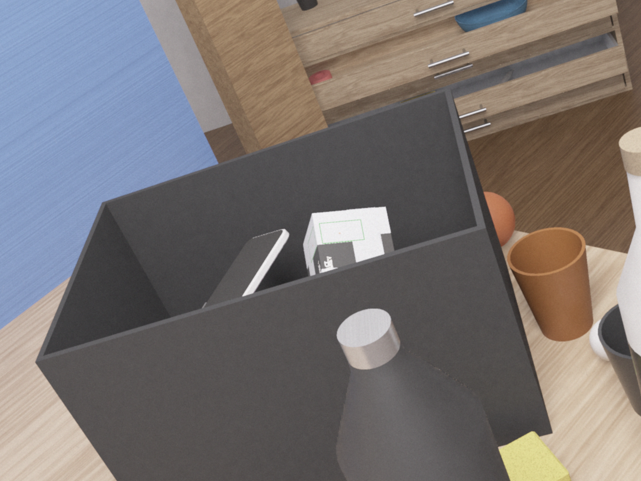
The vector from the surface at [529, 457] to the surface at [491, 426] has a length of 5.6 cm.
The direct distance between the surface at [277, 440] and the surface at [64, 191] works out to 67.3 cm.
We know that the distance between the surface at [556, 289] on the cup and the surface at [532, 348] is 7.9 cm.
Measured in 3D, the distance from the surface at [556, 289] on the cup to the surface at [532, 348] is 7.9 cm.
